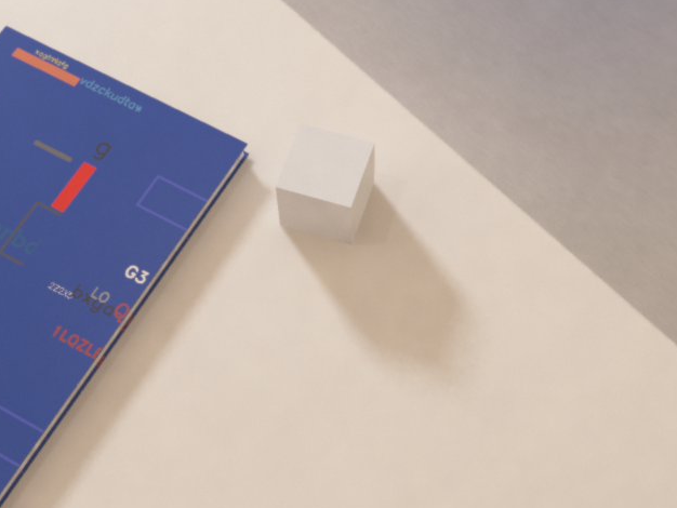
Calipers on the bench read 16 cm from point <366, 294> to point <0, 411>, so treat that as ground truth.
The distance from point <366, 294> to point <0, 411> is 16 cm.
